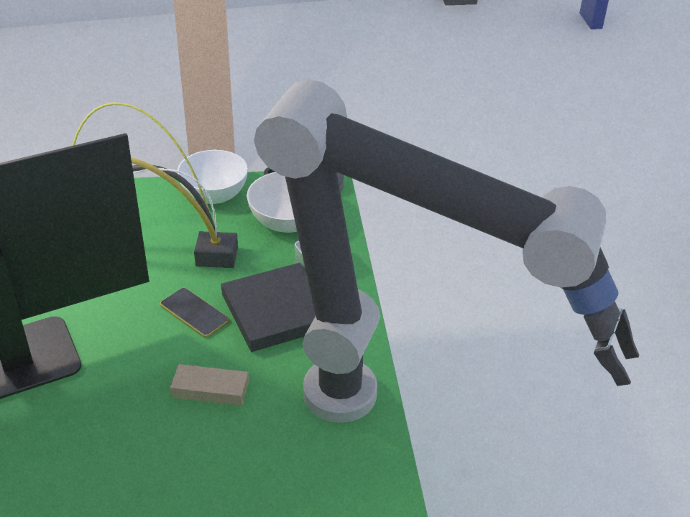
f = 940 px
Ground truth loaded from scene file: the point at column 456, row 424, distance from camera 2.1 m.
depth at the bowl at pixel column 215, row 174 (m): 1.8
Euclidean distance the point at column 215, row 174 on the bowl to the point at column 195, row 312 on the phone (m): 0.4
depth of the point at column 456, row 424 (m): 2.1
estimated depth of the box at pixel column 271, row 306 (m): 1.5
